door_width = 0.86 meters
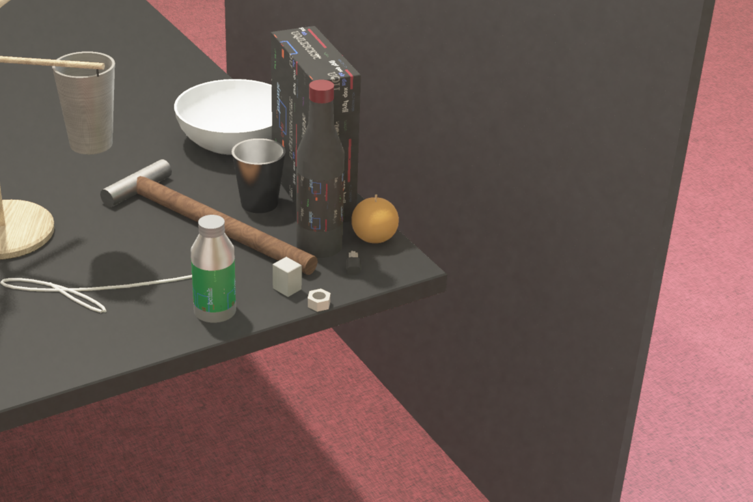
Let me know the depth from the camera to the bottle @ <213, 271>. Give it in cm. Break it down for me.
Real size ≈ 4.9 cm
Edge pixels: (192, 269), (234, 267)
Apparent size = √((234 - 192)² + (269 - 267)²) = 42 px
Focal length ≈ 1280 px
Depth = focal length · real size / apparent size = 1280 · 4.9 / 42 = 149.3 cm
